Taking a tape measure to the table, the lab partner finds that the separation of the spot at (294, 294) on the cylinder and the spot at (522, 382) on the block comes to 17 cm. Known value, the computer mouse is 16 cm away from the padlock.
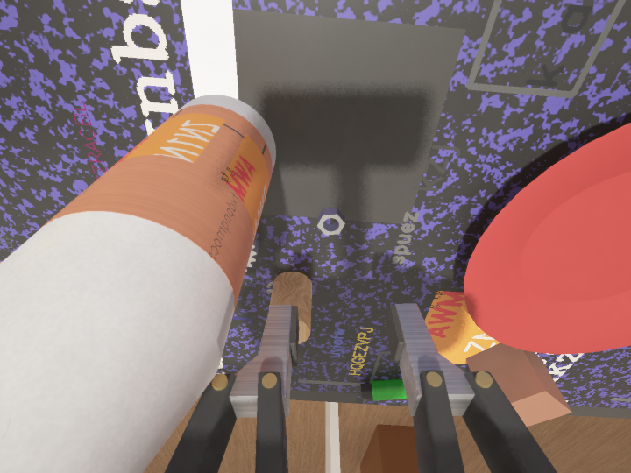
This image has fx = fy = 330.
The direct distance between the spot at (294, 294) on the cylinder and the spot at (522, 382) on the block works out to 17 cm.
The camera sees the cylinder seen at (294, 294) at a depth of 19.5 cm.
